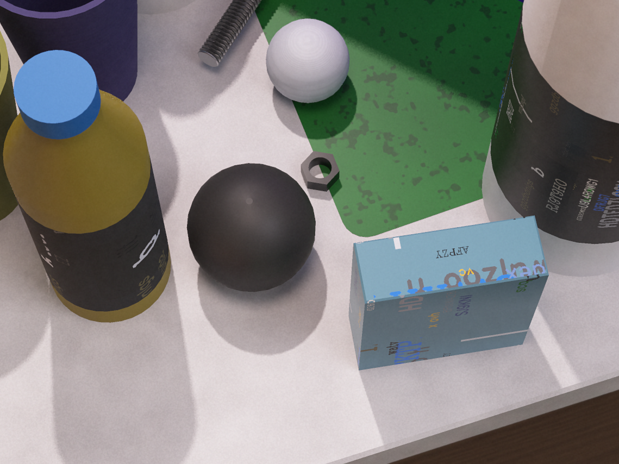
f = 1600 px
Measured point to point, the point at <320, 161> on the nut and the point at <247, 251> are 0.09m apart.
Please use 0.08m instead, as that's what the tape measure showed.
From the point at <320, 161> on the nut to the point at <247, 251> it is 0.08m.
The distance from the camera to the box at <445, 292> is 0.61m.
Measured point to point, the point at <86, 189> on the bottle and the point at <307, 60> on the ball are 0.16m apart.
